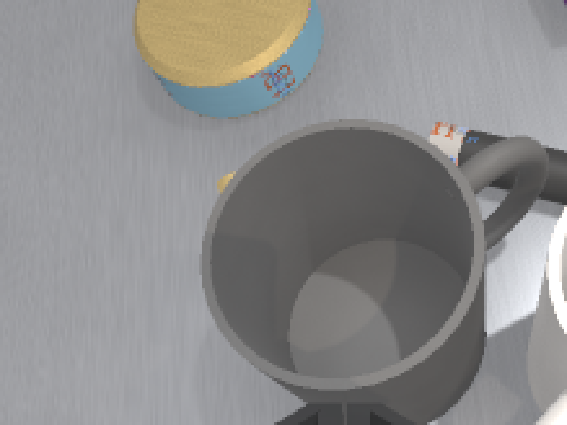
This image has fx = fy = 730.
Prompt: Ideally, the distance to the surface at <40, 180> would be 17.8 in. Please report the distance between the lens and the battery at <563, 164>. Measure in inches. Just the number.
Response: 11

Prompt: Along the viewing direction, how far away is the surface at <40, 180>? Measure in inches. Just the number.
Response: 14.5

